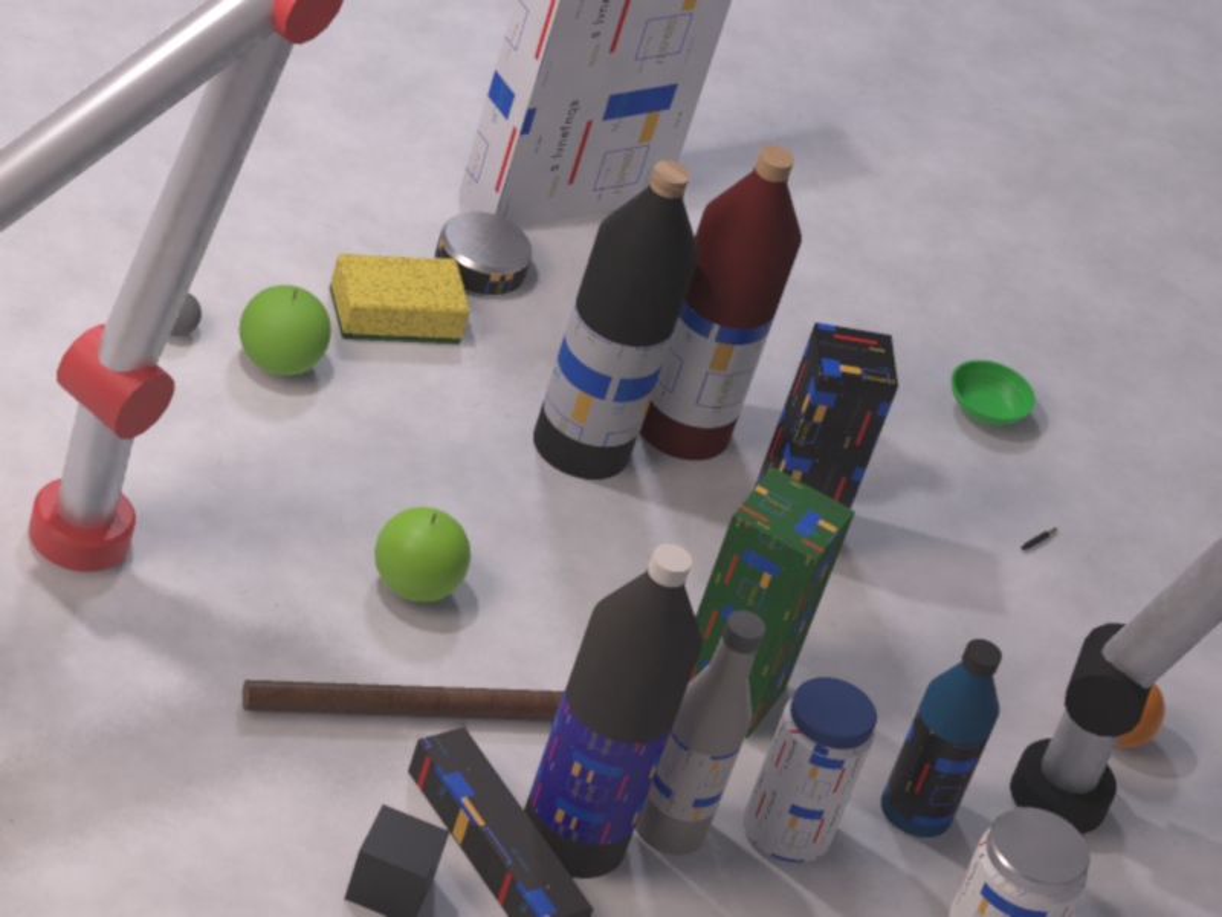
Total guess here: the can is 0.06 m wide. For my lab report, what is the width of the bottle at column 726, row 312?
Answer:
0.08 m
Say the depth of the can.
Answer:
3.96 m
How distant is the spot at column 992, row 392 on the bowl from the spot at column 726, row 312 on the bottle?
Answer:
0.38 m
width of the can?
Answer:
0.08 m
